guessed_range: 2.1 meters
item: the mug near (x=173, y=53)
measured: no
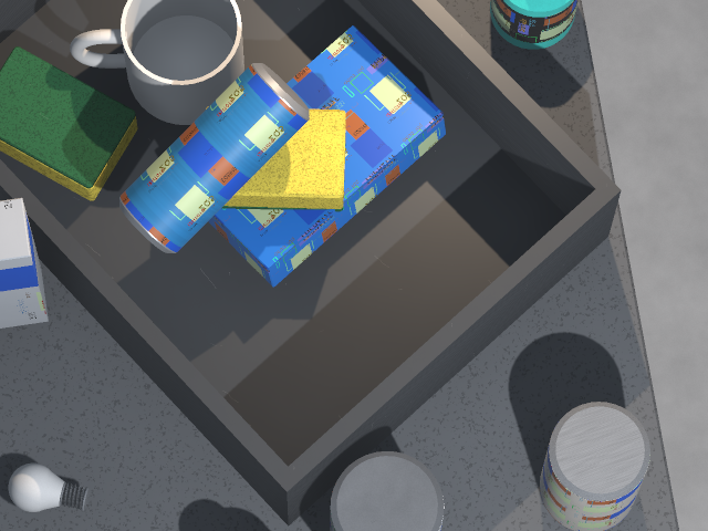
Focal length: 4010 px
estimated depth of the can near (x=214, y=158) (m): 2.63
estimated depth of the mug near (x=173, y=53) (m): 2.79
